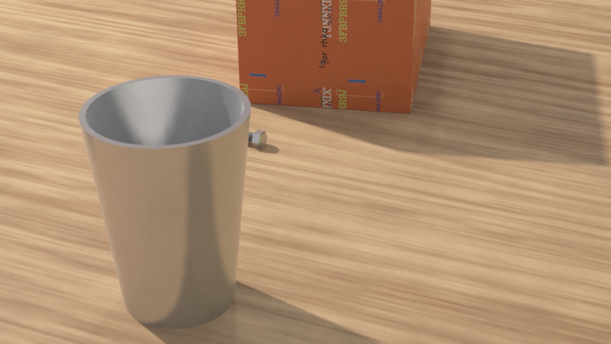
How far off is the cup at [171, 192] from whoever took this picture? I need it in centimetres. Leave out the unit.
47.4

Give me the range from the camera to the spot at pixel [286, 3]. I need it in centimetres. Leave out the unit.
69.3

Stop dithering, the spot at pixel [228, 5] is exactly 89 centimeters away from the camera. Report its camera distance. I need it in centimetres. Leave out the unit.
89

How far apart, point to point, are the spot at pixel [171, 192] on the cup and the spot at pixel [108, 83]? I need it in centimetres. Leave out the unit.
30.4

